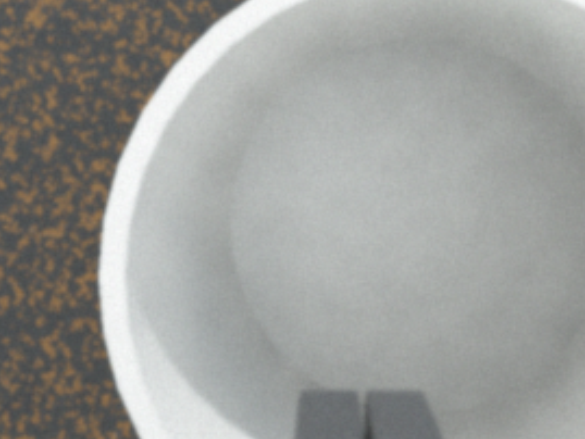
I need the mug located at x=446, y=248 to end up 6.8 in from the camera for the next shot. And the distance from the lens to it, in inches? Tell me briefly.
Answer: The camera is 9.2 in from the mug located at x=446, y=248.
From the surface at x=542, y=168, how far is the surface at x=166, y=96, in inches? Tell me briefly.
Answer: It comes to 4.3 in.
